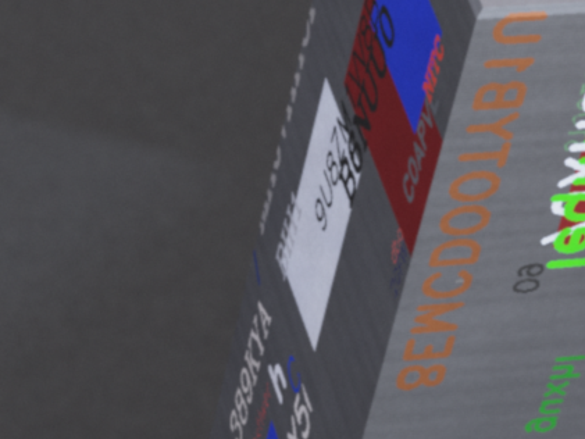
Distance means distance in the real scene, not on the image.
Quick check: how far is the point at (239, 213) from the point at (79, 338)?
3.8 cm

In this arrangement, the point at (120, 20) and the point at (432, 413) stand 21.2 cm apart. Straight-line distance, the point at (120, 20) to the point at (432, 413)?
21.2 cm

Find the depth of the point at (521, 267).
46.9 cm

